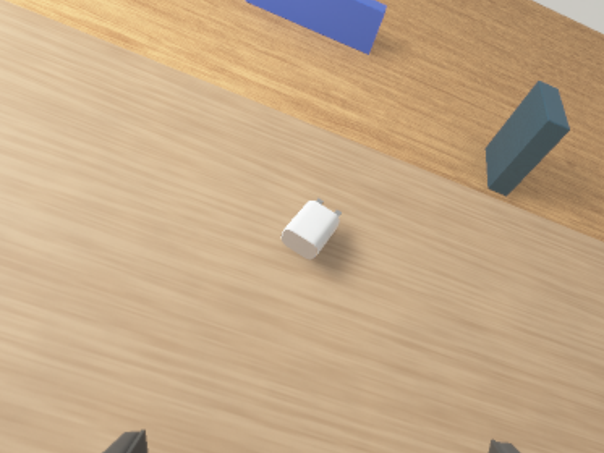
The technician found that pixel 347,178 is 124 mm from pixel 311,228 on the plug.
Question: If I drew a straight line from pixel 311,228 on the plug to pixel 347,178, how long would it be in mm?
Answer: I get 124 mm.

